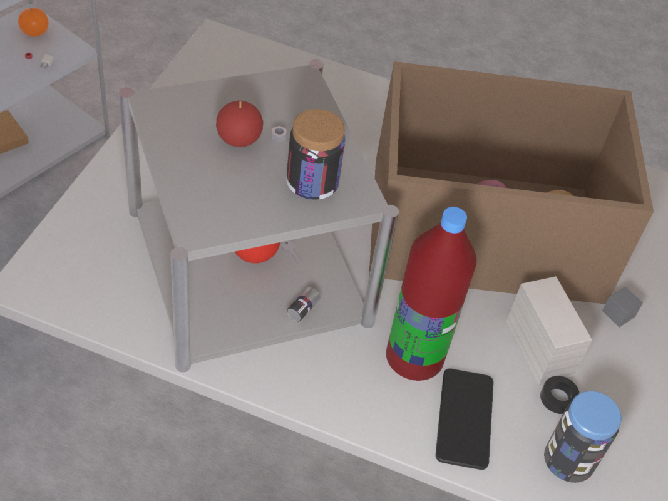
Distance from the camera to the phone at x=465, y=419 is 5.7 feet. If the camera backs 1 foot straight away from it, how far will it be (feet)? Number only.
6.7
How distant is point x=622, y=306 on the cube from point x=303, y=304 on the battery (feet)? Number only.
2
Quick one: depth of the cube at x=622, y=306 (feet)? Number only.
6.2
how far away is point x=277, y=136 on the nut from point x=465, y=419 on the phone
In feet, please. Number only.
1.9
